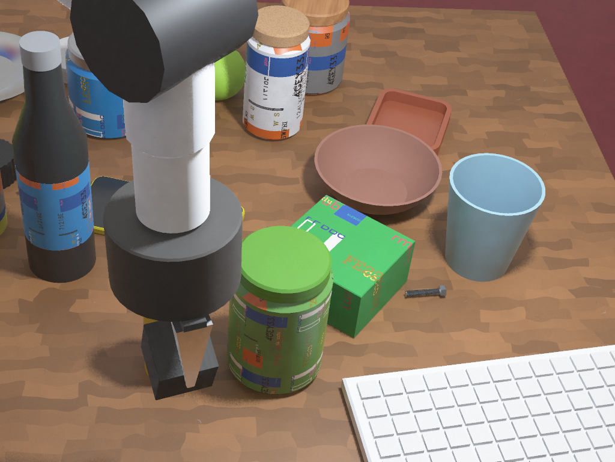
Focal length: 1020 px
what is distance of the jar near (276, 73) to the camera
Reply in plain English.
About 1.023 meters.

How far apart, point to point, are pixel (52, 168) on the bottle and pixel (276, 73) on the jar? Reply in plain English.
approx 0.287 meters

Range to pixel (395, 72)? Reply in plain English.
Its depth is about 1.203 meters.

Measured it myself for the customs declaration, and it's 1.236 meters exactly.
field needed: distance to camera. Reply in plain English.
According to the information above, 1.236 meters.

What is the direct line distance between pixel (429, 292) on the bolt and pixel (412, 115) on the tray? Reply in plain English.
I get 0.283 meters.

